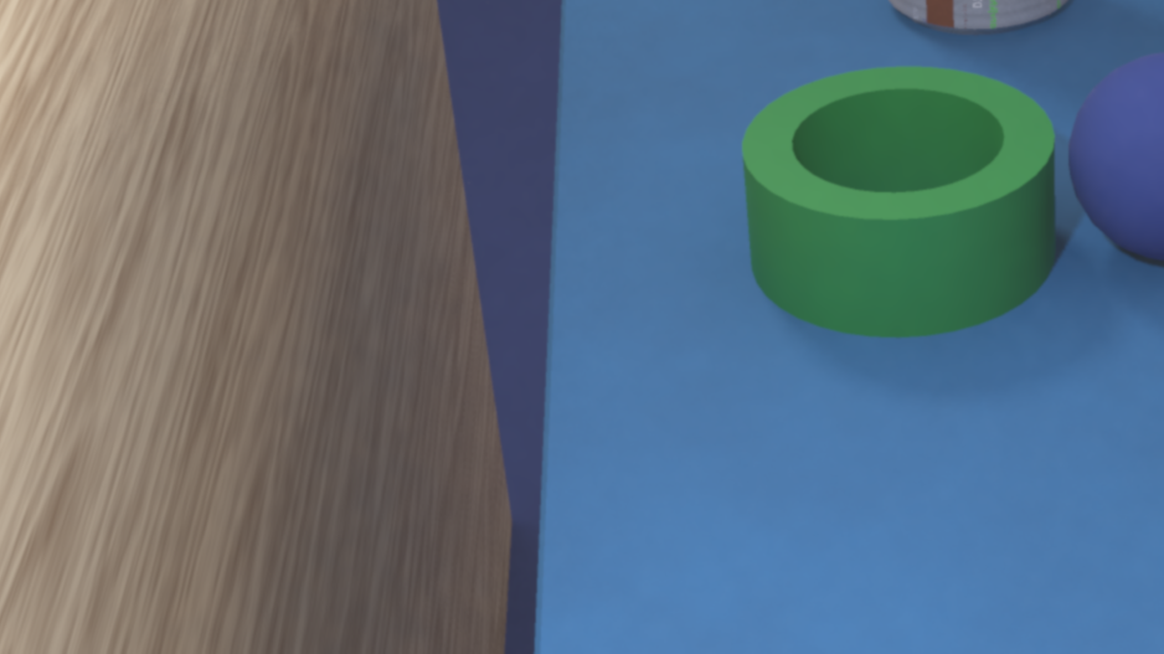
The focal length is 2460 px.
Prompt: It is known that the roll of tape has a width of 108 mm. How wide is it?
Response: 108 mm.

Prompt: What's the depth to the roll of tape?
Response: 833 mm.

